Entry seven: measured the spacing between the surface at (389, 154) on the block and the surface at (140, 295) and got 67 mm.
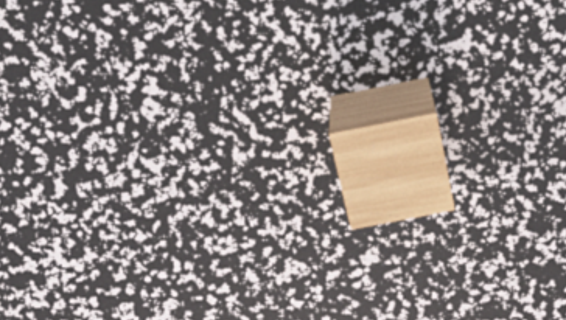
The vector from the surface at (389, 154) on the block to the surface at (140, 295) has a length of 67 mm.
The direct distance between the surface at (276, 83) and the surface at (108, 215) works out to 44 mm.
